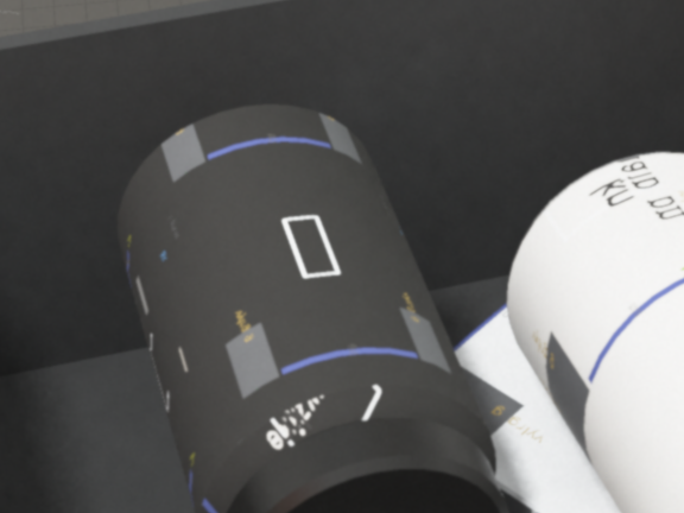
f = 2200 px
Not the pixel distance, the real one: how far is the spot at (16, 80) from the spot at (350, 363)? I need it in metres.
0.146 metres
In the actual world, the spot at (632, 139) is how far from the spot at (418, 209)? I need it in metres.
0.065 metres
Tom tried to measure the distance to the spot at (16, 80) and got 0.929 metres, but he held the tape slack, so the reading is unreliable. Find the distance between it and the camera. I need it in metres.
0.563 metres
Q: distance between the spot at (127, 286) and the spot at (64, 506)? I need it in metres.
0.066 metres
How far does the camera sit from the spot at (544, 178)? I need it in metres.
0.637 metres
